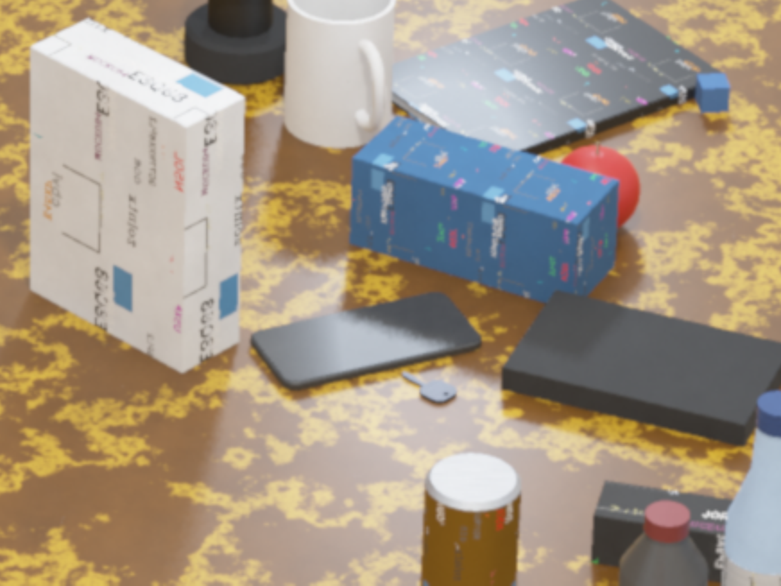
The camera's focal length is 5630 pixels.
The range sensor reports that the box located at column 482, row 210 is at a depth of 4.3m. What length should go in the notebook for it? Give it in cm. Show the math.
Distance = 430.0 cm (as stated)
Edges: (352, 174), (615, 251)
Size in the image = √((615 − 352)² + (251 − 174)²) = 274 px
Real size = distance × size in the image / focal length = 430.0 × 274 / 5630 = 20.9 cm
